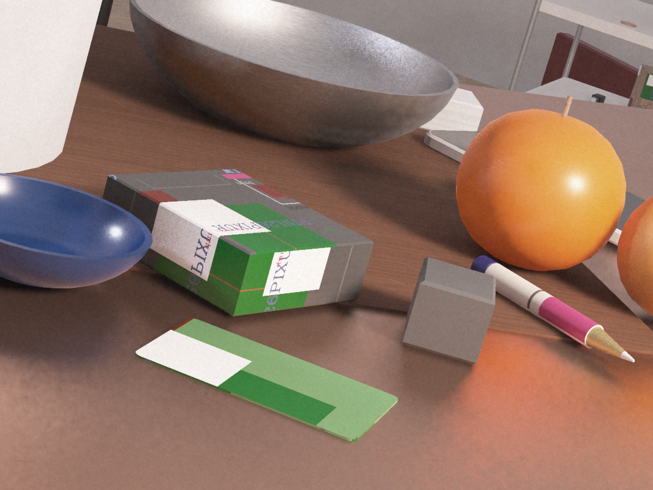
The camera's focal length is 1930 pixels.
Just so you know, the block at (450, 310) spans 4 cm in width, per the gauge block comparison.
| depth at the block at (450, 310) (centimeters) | 96 |
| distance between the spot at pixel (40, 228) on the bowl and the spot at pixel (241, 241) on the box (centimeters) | 10 |
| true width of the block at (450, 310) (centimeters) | 4 |
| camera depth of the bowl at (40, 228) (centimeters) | 95 |
